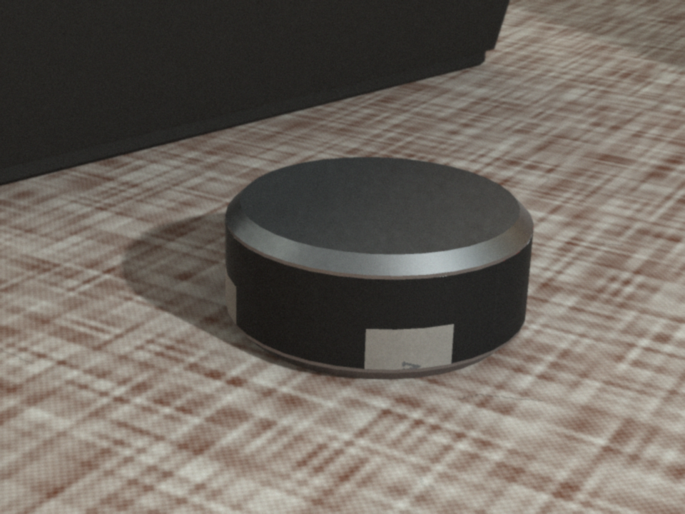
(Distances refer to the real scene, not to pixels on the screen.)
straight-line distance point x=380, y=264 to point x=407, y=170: 6.8 centimetres
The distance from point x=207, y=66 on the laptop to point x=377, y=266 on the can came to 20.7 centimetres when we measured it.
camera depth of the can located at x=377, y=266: 31.7 centimetres
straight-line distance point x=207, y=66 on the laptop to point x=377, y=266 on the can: 20.7 centimetres
